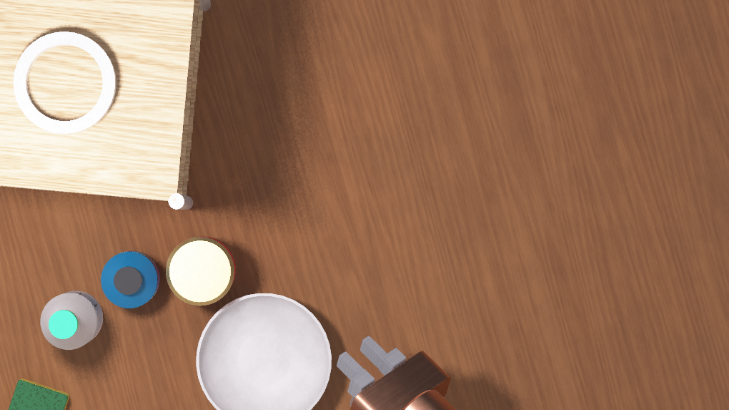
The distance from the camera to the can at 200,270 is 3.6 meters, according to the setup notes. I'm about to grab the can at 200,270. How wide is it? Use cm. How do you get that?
Depth ≈ 360.0 cm (given)
Edges: (166, 270), (235, 270)
Size in the image = 235 − 166 = 69 px
Focal length ≈ 3320 px
Physical size = depth × size in the image ÷ focal length = 360.0 × 69 ÷ 3320 = 7.5 cm
